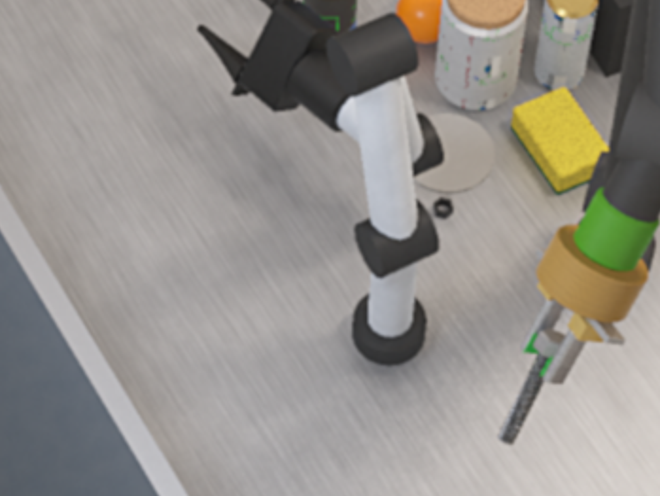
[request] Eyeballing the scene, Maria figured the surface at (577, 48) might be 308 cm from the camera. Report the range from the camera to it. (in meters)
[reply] 2.42
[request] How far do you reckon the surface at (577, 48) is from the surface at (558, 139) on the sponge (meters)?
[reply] 0.1
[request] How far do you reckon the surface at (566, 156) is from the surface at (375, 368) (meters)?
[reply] 0.31
